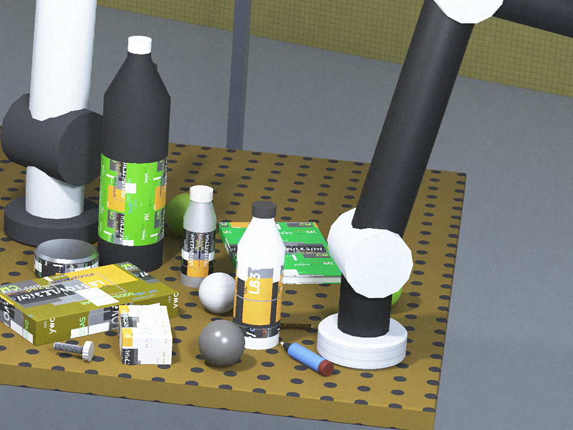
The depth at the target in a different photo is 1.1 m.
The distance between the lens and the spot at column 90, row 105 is 5.75 m.
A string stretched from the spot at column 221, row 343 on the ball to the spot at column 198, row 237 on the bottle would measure 0.28 m.
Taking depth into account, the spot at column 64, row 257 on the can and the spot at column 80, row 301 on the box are 0.15 m apart.
